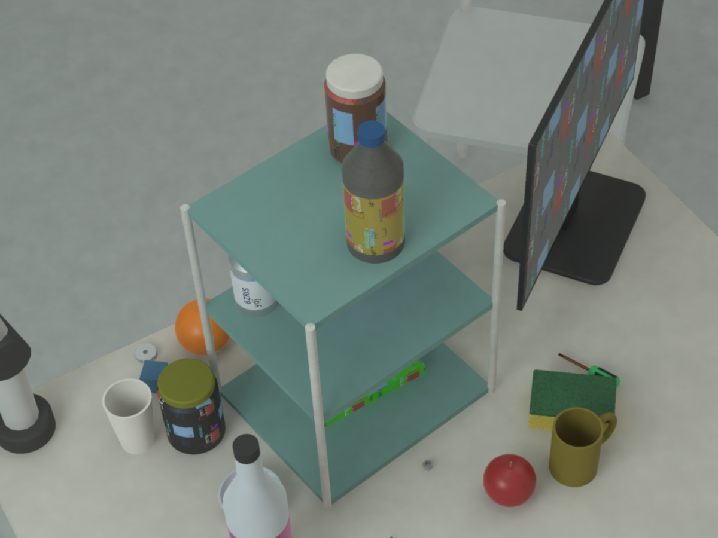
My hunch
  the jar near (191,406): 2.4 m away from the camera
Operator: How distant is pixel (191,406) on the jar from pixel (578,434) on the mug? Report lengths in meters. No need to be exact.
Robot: 0.5 m
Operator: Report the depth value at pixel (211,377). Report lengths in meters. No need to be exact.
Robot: 1.9 m
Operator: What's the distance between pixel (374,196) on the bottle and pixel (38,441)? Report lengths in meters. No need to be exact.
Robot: 0.7 m
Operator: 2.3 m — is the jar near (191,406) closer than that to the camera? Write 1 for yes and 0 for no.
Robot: 1
